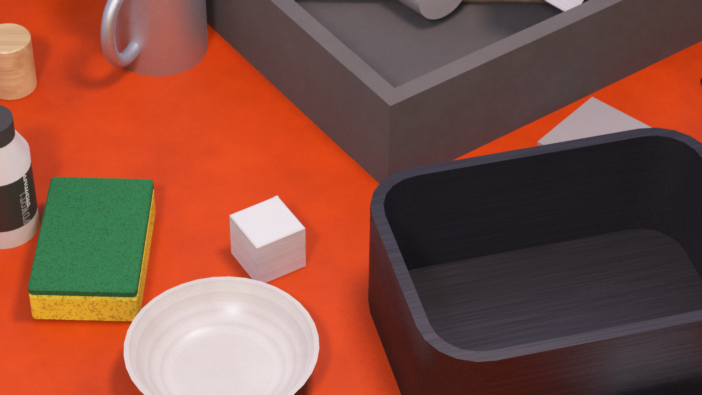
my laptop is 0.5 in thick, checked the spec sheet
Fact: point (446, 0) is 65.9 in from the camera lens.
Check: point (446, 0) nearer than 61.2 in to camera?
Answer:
no
